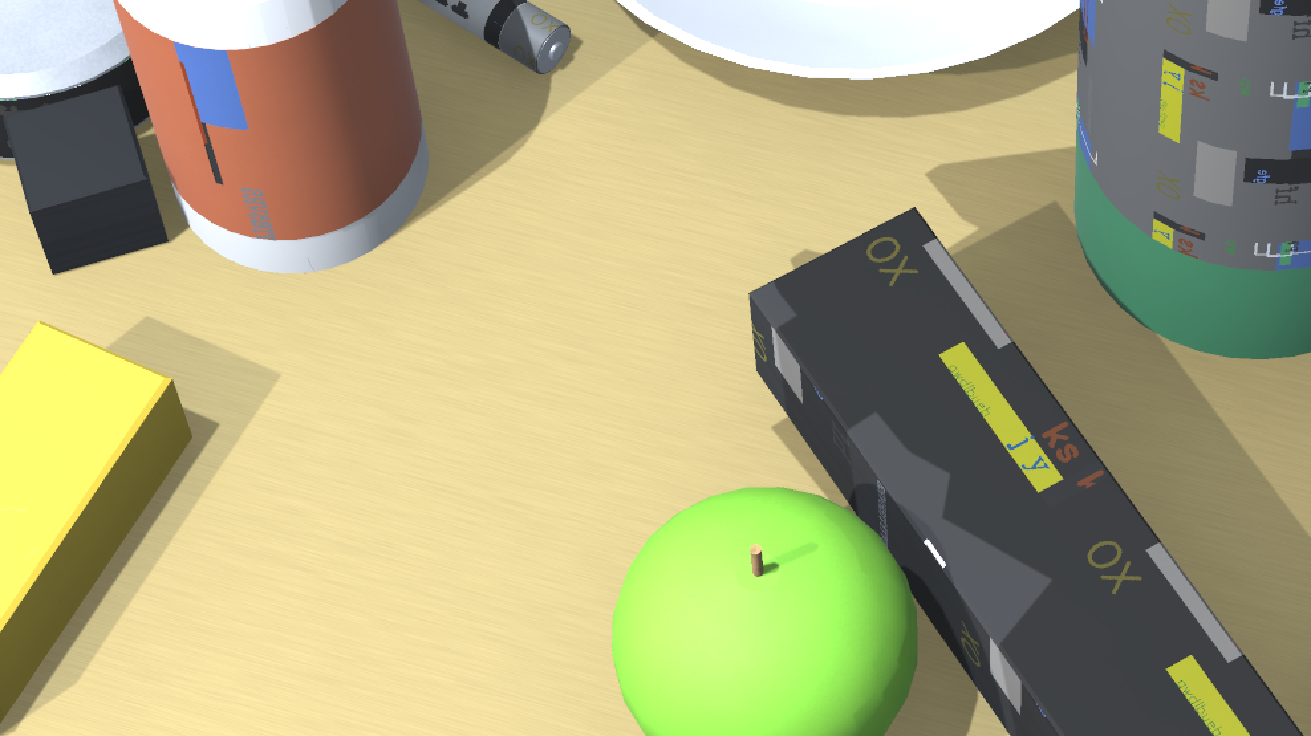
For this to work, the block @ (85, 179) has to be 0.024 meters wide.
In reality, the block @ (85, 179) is 0.029 meters wide.
